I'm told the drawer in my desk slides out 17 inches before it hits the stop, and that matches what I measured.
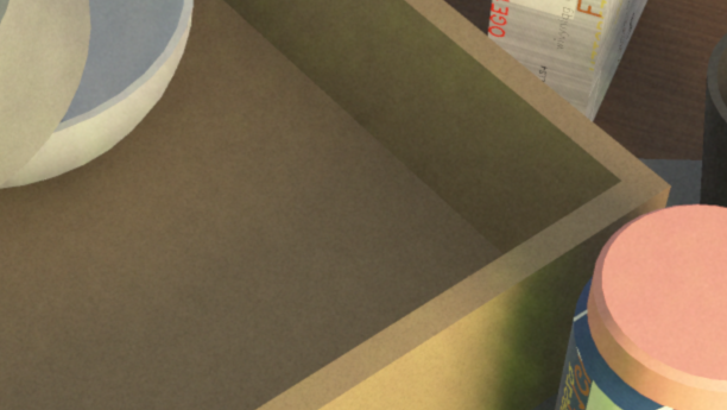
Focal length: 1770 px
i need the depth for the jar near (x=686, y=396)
The depth of the jar near (x=686, y=396) is 17.4 inches.
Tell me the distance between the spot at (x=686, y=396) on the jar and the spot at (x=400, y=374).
The straight-line distance between the spot at (x=686, y=396) on the jar and the spot at (x=400, y=374) is 3.1 inches.
